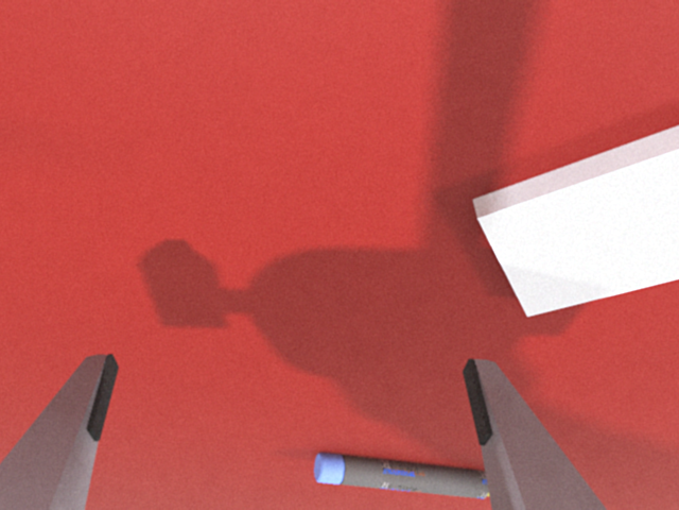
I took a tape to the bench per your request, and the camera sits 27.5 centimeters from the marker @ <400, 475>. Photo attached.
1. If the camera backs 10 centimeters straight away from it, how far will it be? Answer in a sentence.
That would be 37.5 centimeters.
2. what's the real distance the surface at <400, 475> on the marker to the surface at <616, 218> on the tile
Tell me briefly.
Straight line: 19.6 centimeters.
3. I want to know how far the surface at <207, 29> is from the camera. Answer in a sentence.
It's 9.2 centimeters away.
